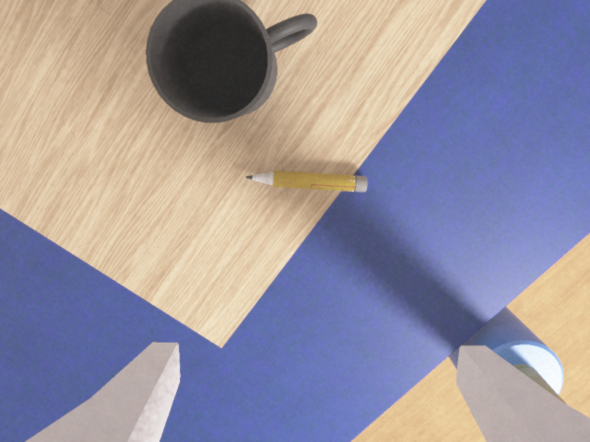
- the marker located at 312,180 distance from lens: 42.4 cm
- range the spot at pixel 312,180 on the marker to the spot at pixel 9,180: 27.6 cm
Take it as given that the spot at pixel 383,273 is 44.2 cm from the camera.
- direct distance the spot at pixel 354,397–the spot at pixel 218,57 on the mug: 34.1 cm
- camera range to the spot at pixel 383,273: 44.2 cm
